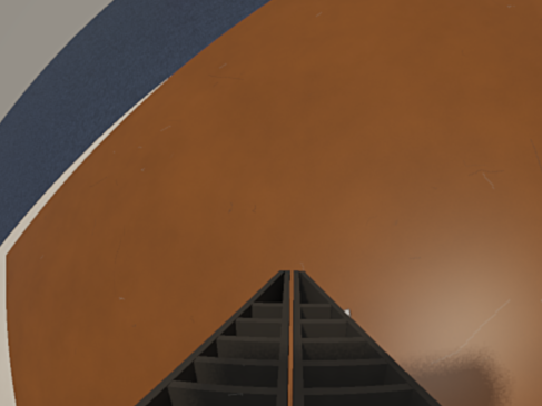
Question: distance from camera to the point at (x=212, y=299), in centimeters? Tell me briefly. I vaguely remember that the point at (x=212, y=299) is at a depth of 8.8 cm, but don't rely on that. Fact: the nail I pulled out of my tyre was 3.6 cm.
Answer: The distance between the lens and the point at (x=212, y=299) is 17.9 cm.

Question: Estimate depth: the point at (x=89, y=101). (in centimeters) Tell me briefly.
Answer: In camera coordinates, the point at (x=89, y=101) has a depth of 226.6 cm.

